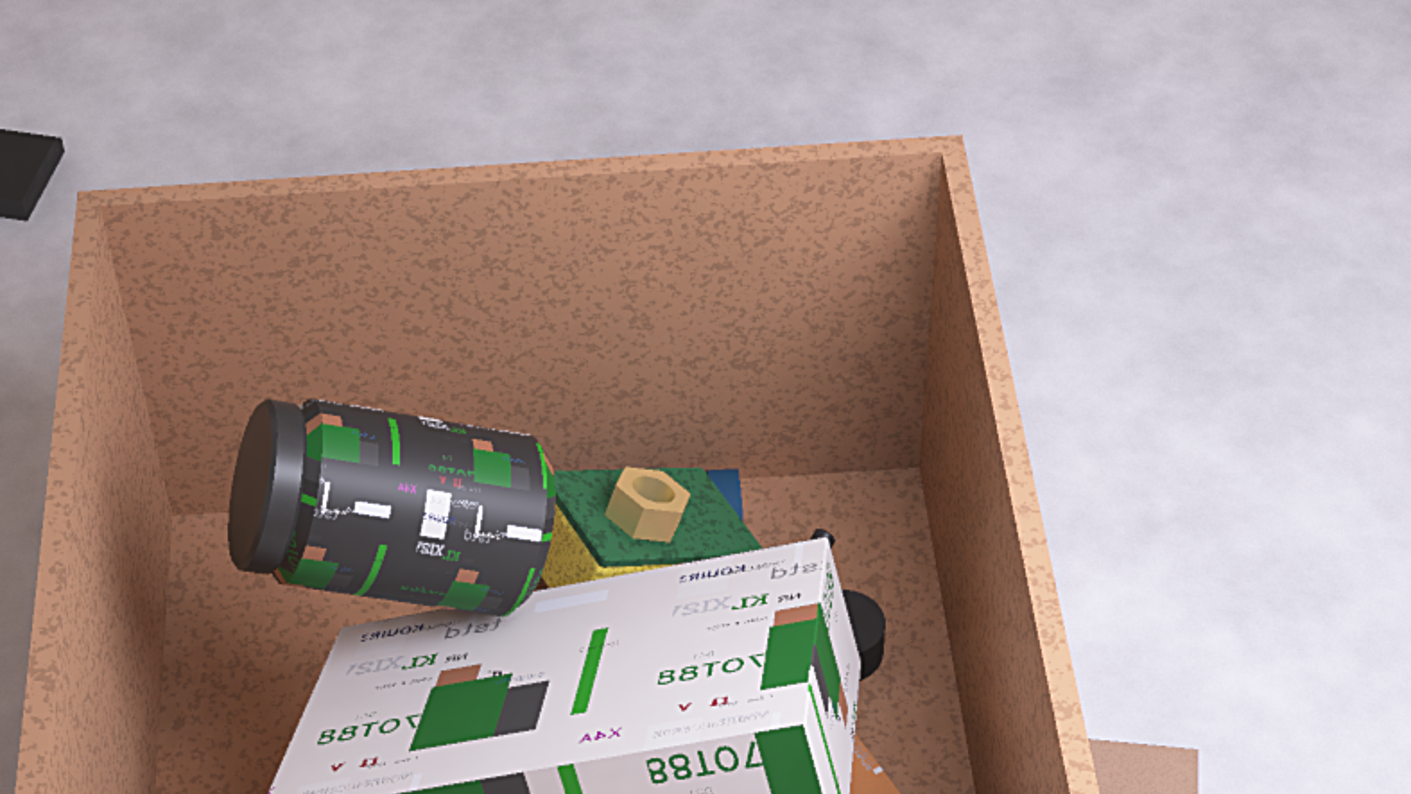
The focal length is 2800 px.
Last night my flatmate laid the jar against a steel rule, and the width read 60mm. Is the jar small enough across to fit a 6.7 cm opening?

Yes

